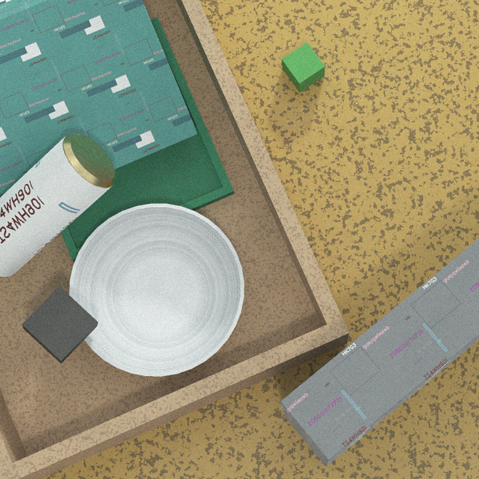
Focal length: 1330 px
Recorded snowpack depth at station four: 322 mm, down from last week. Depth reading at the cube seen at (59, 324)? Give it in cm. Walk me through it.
Physical span ~ 4.3 cm
Edge pixels: (40, 306), (79, 343)
Span in pixels = sqrt((79 - 40)**2 + (343 - 306)**2) = 54 px
Depth = focal length * physical span / span in pixels = 1330 * 4.3 / 54 = 105.9 cm
